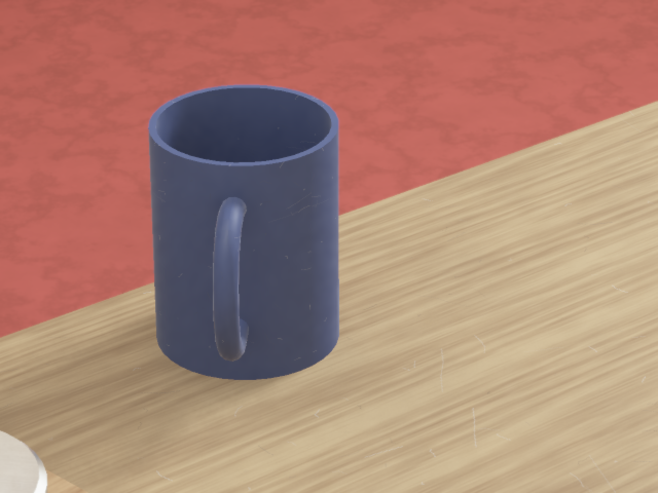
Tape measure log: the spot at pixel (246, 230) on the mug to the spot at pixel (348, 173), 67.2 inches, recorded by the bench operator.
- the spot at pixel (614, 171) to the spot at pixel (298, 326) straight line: 8.2 inches
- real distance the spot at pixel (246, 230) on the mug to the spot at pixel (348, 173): 67.2 inches
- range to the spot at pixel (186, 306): 36.2 inches
